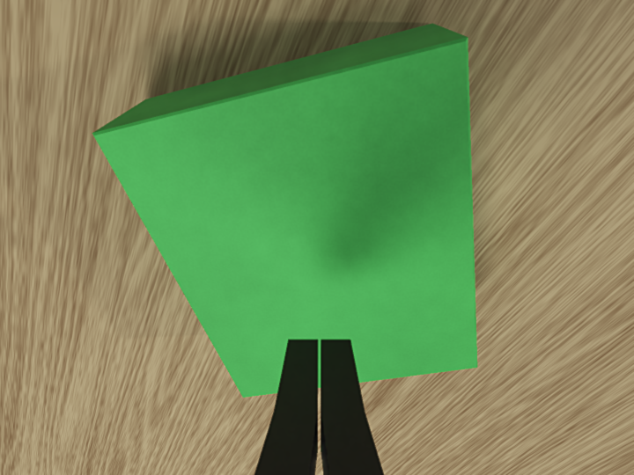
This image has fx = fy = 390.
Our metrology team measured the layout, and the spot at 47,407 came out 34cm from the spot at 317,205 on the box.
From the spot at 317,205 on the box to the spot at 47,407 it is 34cm.
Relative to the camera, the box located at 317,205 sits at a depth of 16cm.
